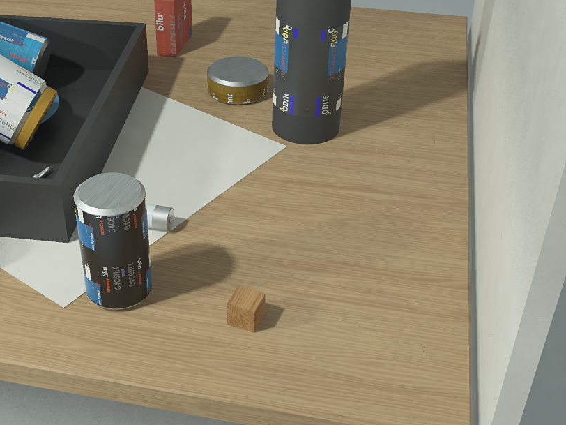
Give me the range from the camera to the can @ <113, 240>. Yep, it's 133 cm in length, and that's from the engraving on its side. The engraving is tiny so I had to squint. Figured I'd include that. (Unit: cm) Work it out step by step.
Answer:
133 cm can't be right, so I'll go by the picture.
Physical span ~ 13.3 cm
Endpoints: (107, 173), (122, 309)
Span in the image = sqrt((122 - 107)**2 + (309 - 173)**2) = 137 px
Focal length ~ 850 px
Distance from the camera = focal length * physical span / span in the image = 850 * 13.3 / 137 = 82.5 cm
